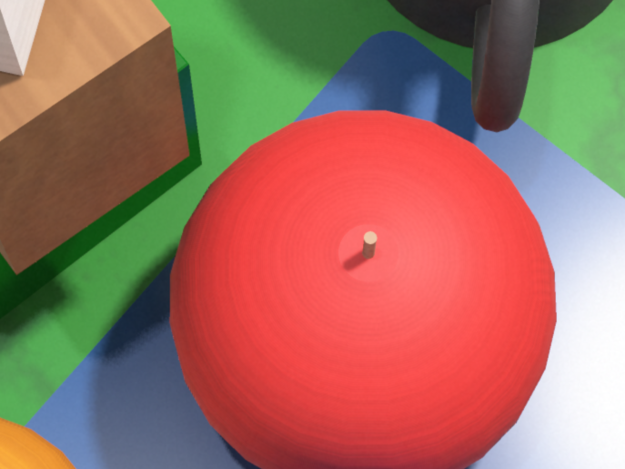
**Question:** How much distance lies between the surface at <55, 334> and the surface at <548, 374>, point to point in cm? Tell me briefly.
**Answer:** About 11 centimeters.

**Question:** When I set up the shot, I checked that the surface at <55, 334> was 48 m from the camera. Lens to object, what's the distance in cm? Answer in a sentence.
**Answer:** 48 m can't be right. It looks like about 48 centimeters.

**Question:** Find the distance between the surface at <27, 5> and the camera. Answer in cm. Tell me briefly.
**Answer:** Somewhere near 34 centimeters.

